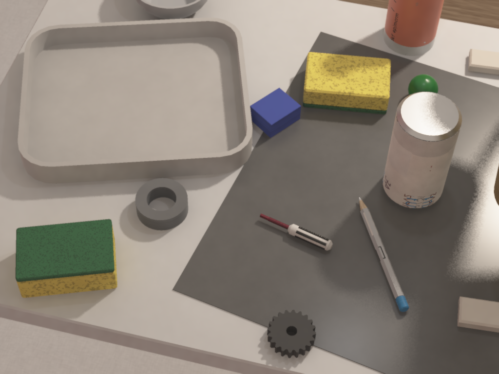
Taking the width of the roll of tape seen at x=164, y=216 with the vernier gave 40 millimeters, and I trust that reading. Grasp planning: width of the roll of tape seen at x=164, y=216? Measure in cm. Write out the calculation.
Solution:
True size ≈ 4.0 cm (your figure)
No estimate is needed, so the answer is 4.0 cm.
